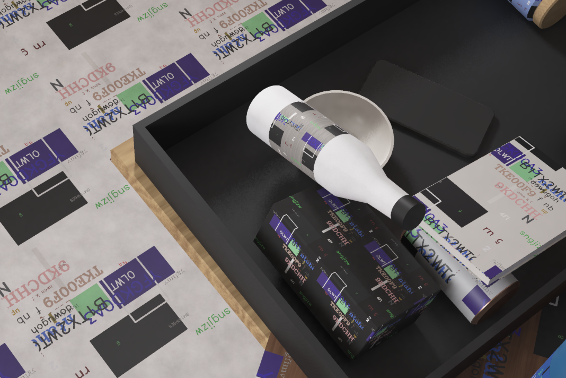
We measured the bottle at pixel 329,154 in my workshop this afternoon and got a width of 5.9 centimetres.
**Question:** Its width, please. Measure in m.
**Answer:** 0.059

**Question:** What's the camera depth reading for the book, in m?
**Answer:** 1.085

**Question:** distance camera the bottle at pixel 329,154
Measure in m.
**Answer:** 1.037

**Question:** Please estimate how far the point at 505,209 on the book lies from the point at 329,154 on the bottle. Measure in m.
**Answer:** 0.198

